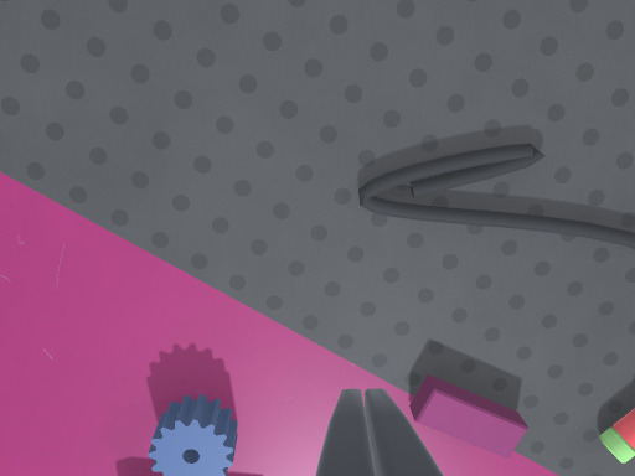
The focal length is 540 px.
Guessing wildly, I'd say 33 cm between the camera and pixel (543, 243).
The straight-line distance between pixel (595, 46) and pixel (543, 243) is 8 cm.
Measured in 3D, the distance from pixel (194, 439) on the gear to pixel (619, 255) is 21 cm.
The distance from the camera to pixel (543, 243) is 24 cm.
